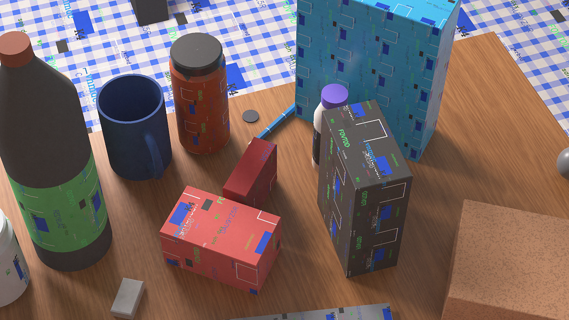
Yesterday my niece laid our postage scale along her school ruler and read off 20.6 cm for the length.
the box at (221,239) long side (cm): 12.7
